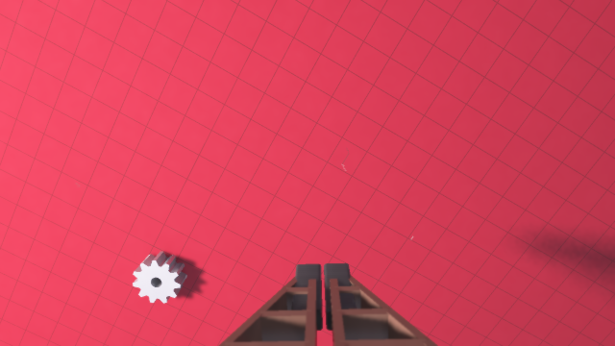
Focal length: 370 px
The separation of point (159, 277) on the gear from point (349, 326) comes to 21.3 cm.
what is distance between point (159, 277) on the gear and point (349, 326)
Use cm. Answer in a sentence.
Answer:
Measured point to point, point (159, 277) on the gear and point (349, 326) are 21.3 cm apart.
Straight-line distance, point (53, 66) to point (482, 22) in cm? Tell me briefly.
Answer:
Straight-line distance, point (53, 66) to point (482, 22): 30.3 cm.
